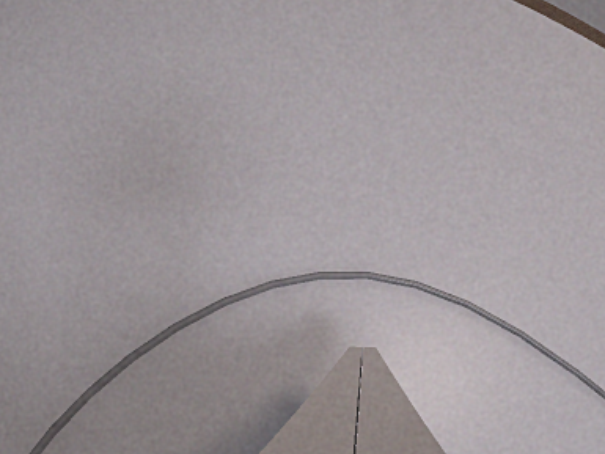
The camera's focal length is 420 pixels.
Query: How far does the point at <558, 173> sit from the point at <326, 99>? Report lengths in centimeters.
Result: 18.9 cm.
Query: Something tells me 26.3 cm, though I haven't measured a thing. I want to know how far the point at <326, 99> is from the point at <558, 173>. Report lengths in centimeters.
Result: 18.9 cm.
